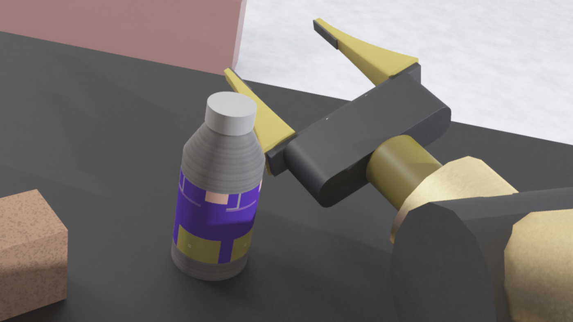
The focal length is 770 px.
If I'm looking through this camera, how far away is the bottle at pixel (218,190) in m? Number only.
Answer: 0.46
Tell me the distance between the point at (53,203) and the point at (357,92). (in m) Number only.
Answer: 1.73
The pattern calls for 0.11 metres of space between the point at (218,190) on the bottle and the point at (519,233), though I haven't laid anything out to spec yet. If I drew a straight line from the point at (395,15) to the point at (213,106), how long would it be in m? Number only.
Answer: 2.43
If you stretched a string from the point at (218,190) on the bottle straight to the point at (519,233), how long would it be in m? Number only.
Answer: 0.18
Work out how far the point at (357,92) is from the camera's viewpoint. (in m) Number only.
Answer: 2.22
